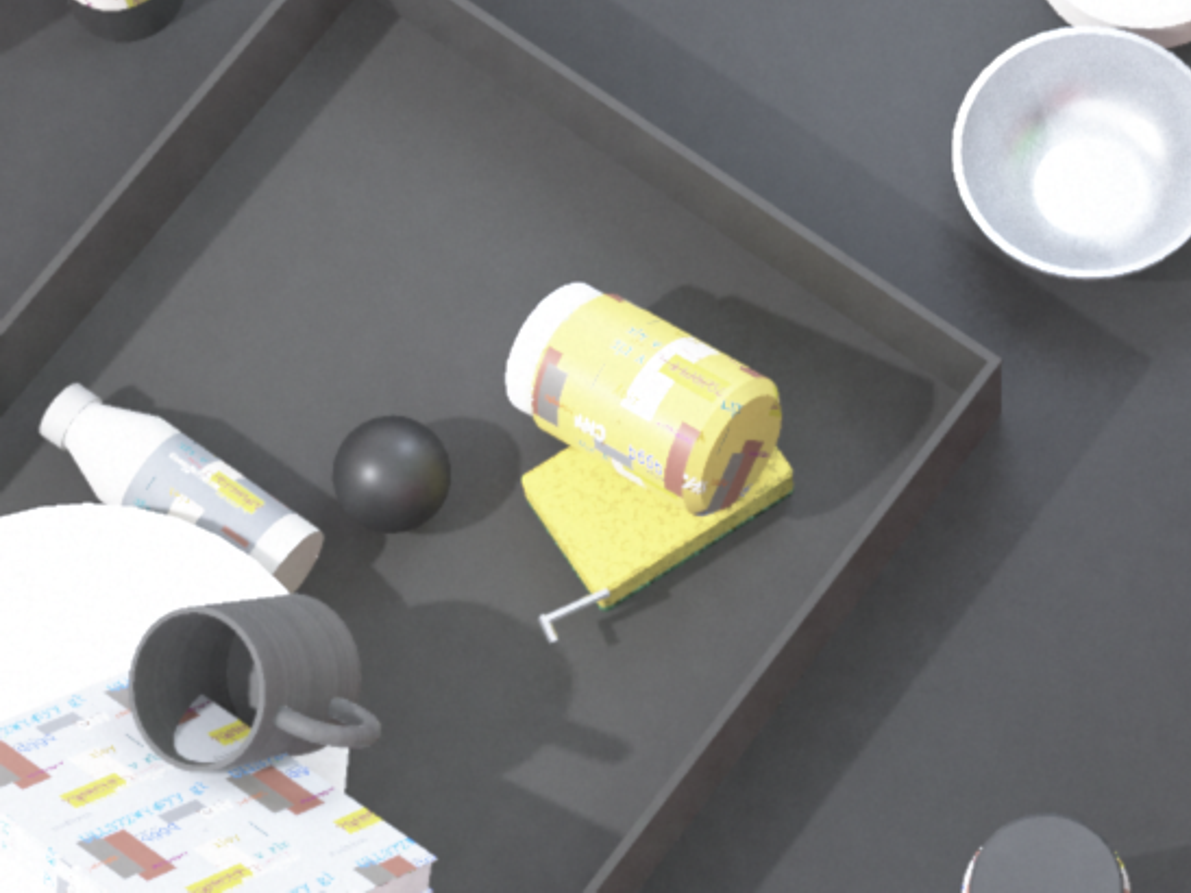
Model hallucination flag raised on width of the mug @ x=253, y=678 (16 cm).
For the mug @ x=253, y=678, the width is 7 cm.
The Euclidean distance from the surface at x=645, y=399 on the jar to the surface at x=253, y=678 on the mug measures 22 cm.
